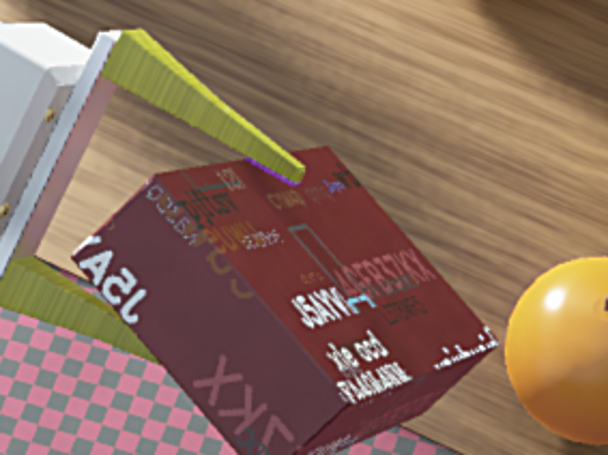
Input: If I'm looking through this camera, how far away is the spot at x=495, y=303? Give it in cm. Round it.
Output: around 143 cm
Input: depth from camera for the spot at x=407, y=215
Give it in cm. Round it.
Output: around 146 cm
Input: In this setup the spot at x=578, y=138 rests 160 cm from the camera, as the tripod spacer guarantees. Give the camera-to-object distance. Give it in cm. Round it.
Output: 160 cm
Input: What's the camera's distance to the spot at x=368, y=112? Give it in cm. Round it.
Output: around 161 cm
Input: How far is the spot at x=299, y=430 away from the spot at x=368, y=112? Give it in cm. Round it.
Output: around 61 cm
